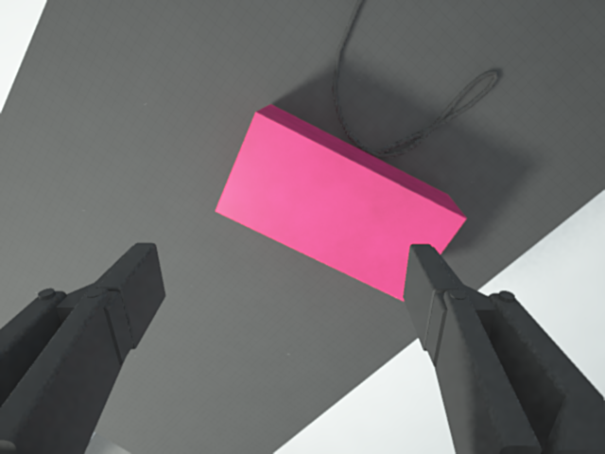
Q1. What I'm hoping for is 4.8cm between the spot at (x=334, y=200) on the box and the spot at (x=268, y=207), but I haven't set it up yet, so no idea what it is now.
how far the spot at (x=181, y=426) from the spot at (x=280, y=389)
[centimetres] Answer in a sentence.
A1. Between the spot at (x=181, y=426) and the spot at (x=280, y=389), the distance is 18.5cm.

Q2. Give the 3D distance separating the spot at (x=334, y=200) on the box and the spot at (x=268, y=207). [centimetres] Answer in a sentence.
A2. In the real scene, the spot at (x=334, y=200) on the box and the spot at (x=268, y=207) are separated by 6.2cm, point to point.

